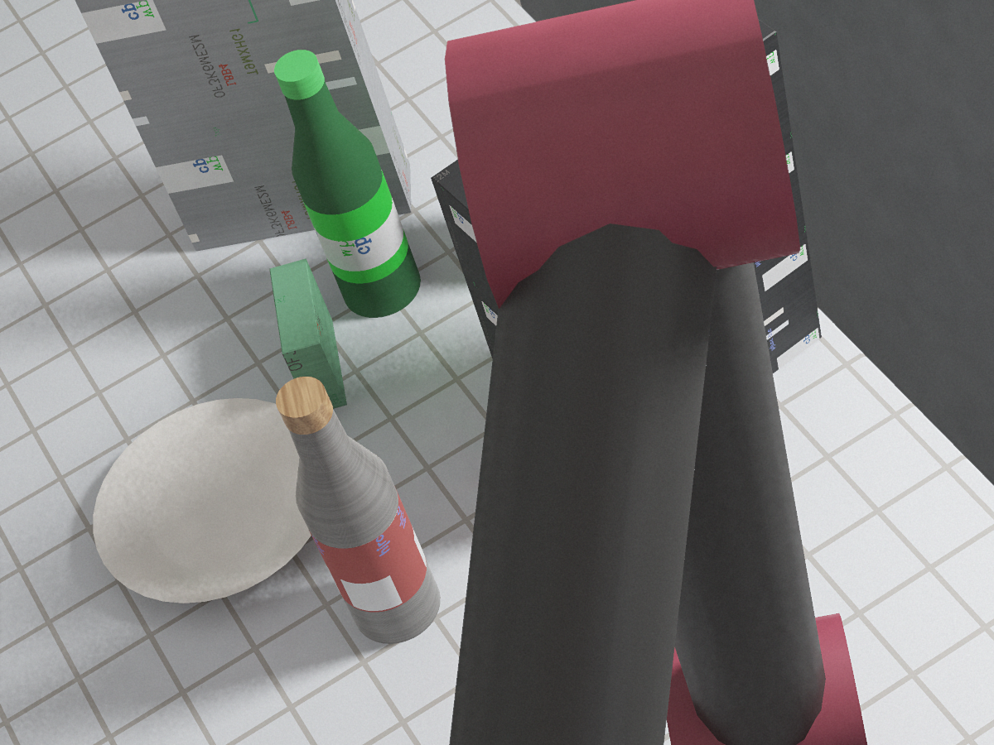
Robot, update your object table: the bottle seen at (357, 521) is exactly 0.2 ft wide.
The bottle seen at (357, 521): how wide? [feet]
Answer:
0.2
